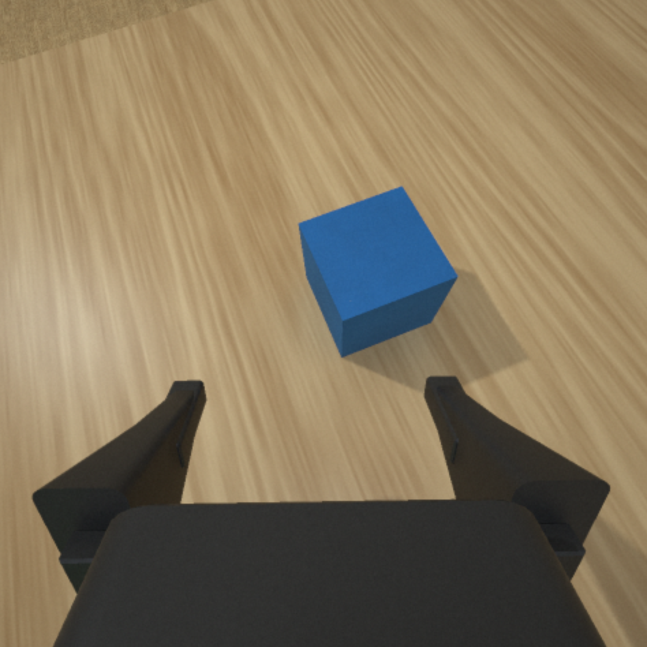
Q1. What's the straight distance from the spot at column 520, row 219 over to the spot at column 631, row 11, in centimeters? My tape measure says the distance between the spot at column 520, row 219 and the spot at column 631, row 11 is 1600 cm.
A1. I think there's been a mix-up: it looks like 20.5 cm, not 1600 cm.

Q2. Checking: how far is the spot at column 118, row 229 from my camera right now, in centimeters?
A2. 23.2 cm

